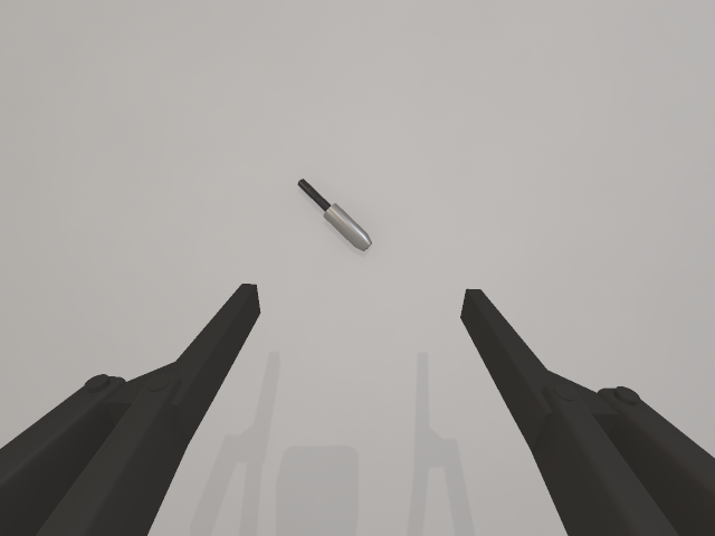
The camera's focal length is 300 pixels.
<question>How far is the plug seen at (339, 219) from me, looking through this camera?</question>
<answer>20.3 centimeters from the camera.</answer>
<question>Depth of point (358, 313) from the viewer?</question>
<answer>21.5 centimeters.</answer>
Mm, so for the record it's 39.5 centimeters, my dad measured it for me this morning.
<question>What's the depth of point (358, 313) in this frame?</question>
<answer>That's 39.5 centimeters.</answer>
